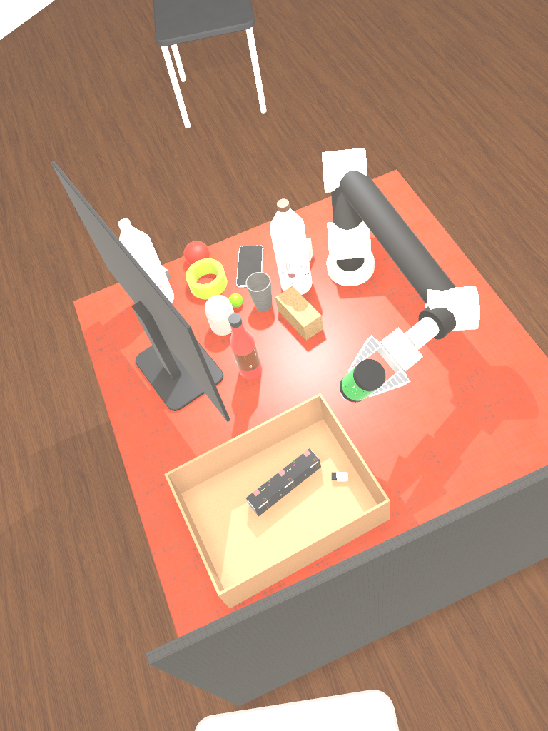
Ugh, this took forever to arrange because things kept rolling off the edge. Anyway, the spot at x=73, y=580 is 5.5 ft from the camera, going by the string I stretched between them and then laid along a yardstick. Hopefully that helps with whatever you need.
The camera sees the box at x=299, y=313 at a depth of 4.5 ft.
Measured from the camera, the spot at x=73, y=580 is 5.5 ft away.
